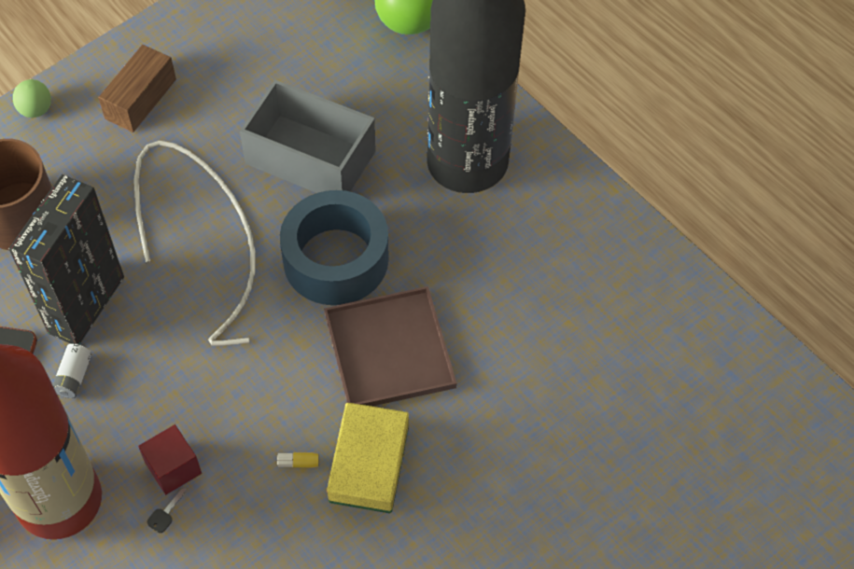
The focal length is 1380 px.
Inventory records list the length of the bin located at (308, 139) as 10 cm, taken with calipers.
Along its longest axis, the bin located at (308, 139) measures 10 cm.
